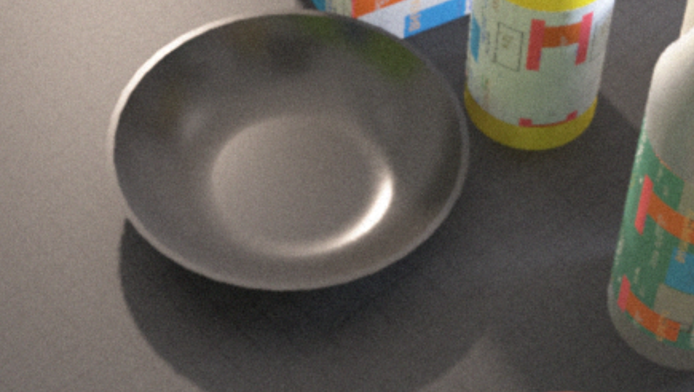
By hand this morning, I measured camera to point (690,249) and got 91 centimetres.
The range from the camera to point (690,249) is 91 centimetres.
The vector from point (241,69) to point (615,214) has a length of 24 centimetres.
